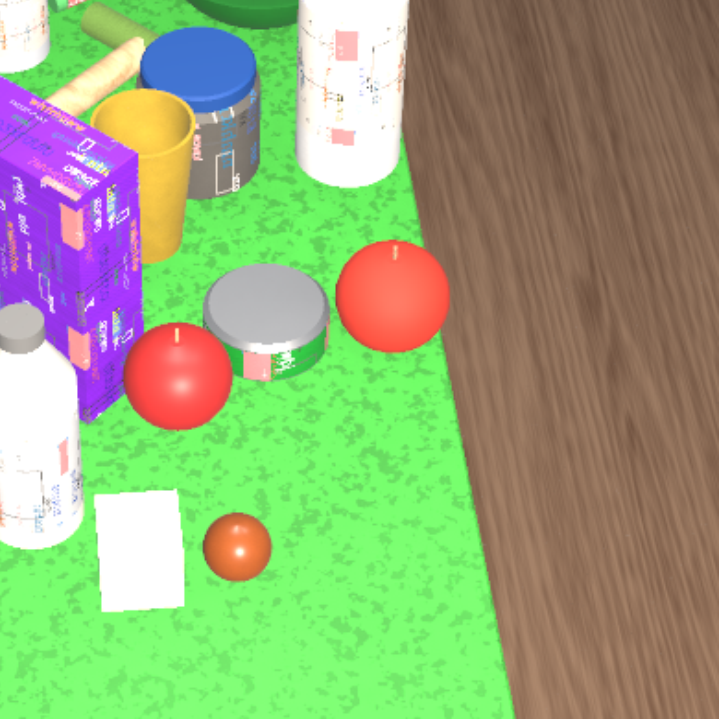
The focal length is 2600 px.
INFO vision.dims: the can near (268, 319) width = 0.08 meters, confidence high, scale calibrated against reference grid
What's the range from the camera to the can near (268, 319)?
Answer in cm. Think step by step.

Real size = 8.0 cm (as stated)
Edges: (203, 322), (329, 322)
Size in pixels = 329 - 203 = 126 px
Depth = focal length × real size / size in pixels = 2600 × 8.0 / 126 = 165.1 cm
